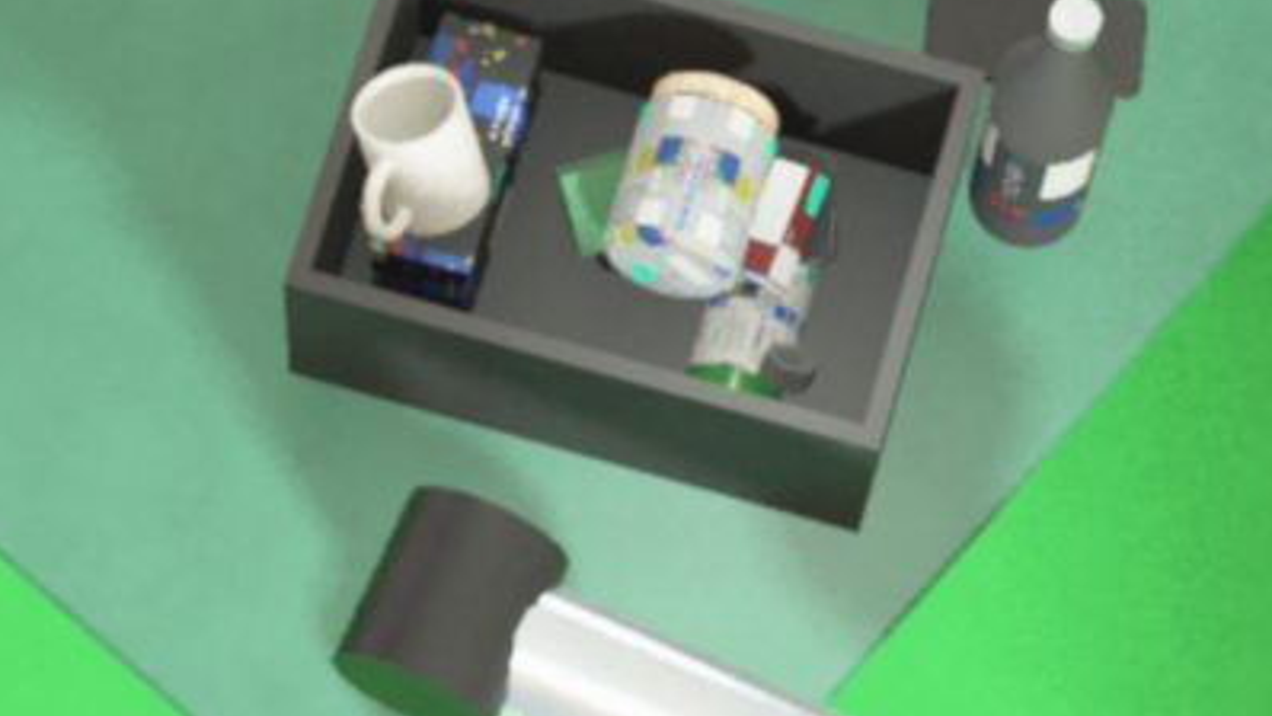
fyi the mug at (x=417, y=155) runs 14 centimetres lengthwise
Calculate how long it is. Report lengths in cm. It's 14 centimetres.
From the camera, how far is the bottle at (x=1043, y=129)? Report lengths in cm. 495 centimetres from the camera.
